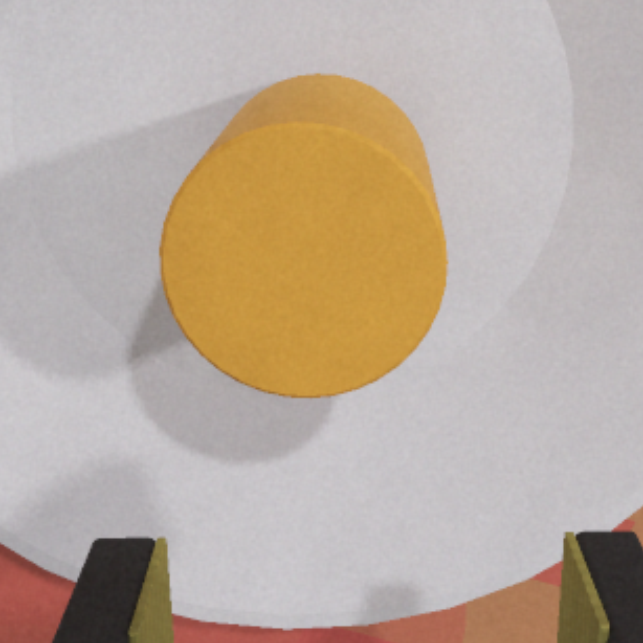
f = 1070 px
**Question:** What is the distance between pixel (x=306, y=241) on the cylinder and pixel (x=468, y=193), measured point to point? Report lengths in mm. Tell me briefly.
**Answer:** Approximately 56 millimeters.

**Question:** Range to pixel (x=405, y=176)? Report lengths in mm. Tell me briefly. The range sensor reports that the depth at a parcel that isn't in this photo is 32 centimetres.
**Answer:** Roughly 133 millimeters from the viewpoint.

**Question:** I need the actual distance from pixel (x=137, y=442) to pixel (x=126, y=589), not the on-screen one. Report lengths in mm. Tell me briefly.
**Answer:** Approximately 92 millimeters.

